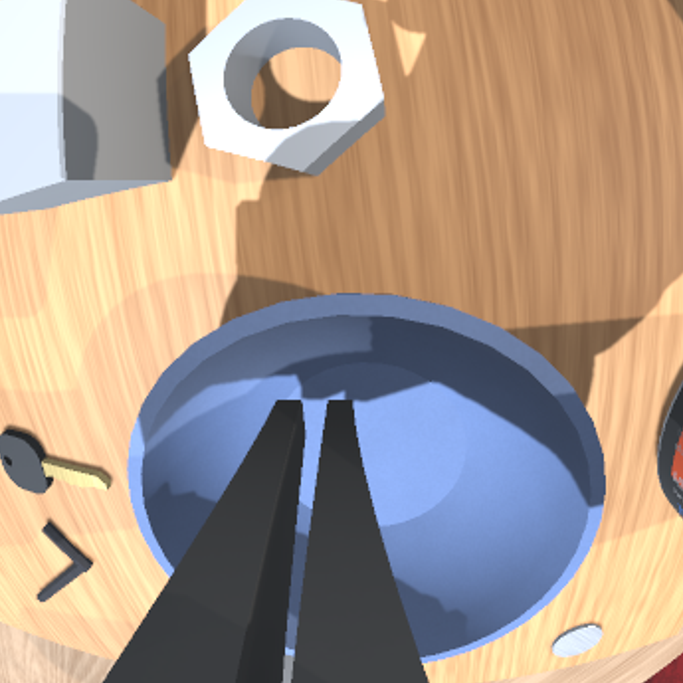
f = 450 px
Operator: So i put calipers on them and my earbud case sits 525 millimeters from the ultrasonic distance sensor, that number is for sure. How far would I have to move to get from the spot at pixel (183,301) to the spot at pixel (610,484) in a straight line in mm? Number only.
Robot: 121
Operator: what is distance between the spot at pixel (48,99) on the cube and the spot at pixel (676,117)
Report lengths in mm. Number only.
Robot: 125
